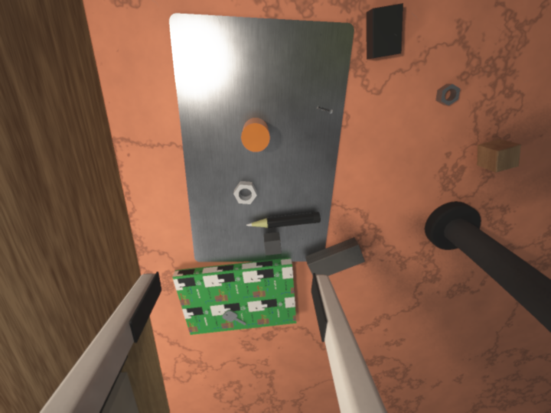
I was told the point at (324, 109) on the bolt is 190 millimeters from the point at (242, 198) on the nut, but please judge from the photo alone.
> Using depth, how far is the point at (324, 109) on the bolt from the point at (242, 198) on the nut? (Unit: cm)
18.4cm
